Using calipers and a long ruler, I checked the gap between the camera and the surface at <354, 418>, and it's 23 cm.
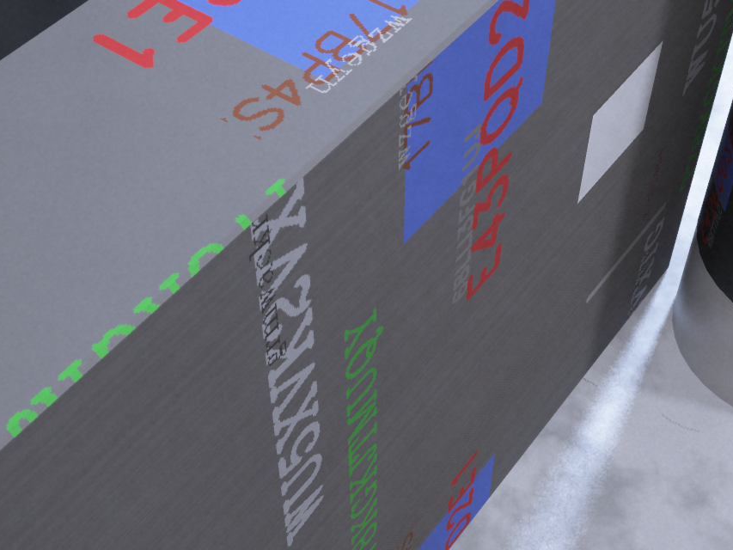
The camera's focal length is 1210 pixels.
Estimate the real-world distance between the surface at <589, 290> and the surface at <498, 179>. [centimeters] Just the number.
10.6

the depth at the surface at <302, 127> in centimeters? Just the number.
17.6

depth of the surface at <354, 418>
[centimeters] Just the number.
23

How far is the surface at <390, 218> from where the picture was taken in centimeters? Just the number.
20.1

